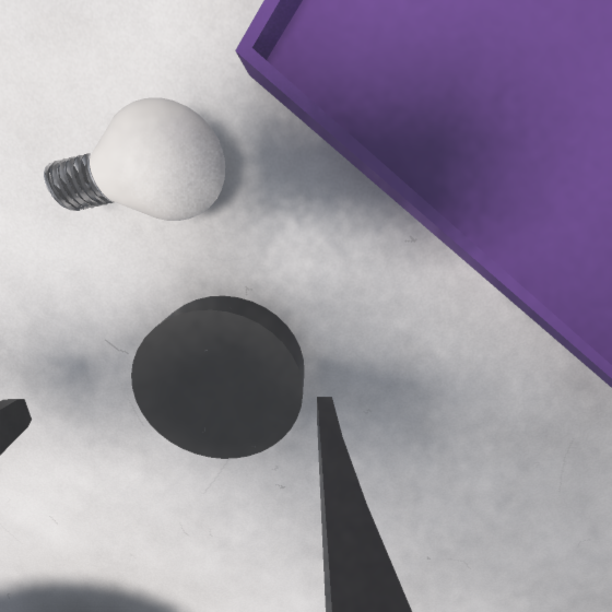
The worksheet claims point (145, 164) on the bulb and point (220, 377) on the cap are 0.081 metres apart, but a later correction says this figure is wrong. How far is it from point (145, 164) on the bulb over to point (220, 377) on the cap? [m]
0.059 metres

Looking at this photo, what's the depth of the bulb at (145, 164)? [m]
0.066 metres

